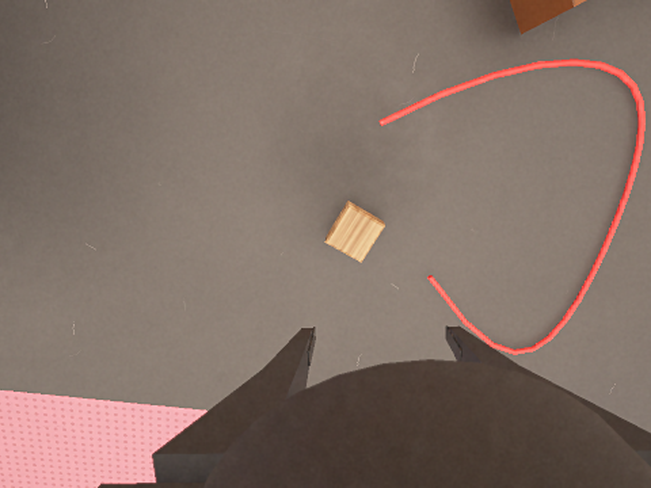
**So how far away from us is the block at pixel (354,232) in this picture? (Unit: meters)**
It's roughly 0.228m from the lens.

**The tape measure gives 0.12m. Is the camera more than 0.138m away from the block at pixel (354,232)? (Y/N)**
N

